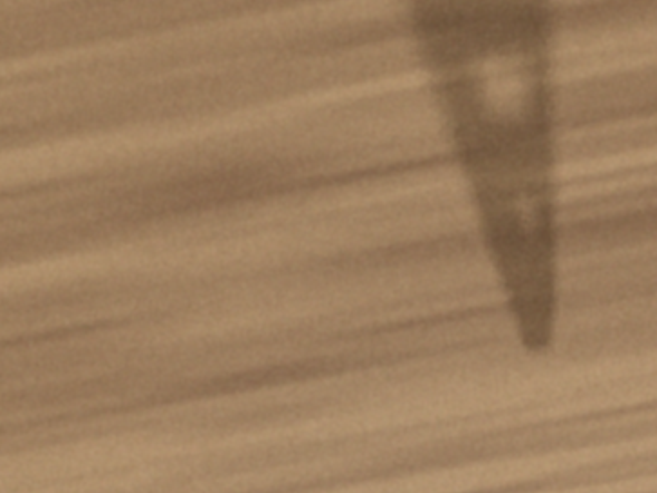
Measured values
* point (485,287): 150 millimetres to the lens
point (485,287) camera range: 150 millimetres.
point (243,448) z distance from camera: 152 millimetres.
